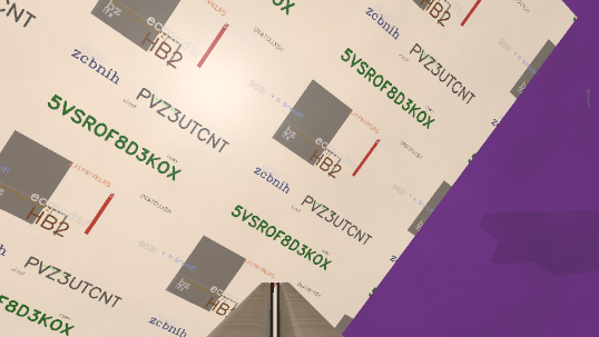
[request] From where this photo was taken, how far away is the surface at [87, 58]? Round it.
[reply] 0.15 metres.
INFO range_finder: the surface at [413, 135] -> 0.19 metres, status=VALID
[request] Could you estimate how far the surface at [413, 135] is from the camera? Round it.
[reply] 0.19 metres.
